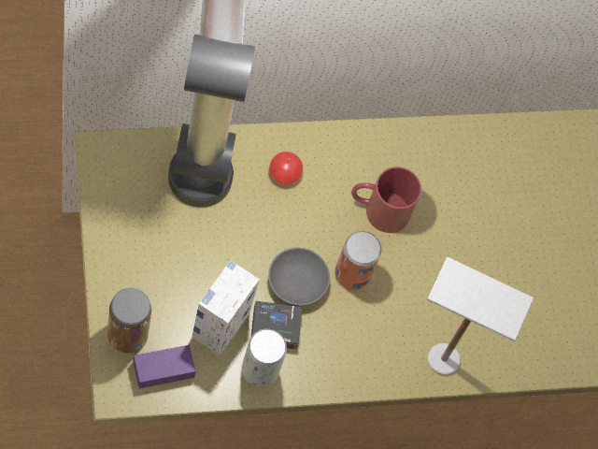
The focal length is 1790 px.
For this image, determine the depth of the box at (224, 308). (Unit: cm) approximately 298 cm
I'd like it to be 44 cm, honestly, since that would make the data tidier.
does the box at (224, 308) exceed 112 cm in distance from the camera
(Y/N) Y
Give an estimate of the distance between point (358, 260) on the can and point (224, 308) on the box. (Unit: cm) approximately 26 cm
